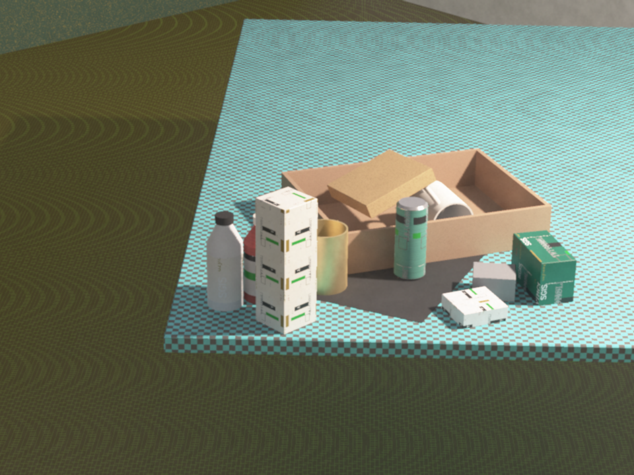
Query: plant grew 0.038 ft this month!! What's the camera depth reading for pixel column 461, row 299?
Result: about 8.1 ft
